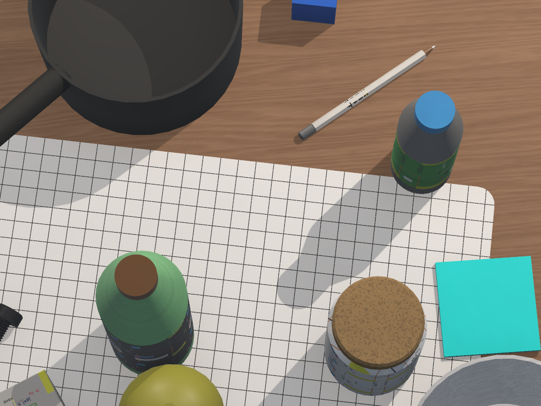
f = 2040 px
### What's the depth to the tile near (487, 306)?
5.4 ft.

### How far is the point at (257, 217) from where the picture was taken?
5.4 ft.

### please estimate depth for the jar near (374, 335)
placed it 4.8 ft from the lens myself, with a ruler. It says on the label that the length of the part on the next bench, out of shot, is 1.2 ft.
4.8 ft.

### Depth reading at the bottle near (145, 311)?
4.6 ft.

